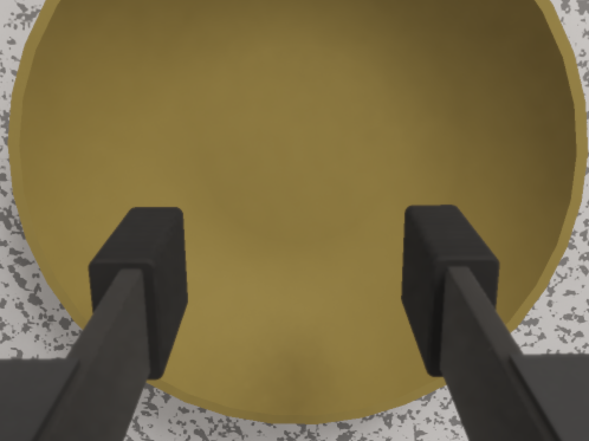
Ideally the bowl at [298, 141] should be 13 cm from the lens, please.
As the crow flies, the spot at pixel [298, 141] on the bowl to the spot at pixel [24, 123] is 8 cm.
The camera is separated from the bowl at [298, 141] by 22 cm.
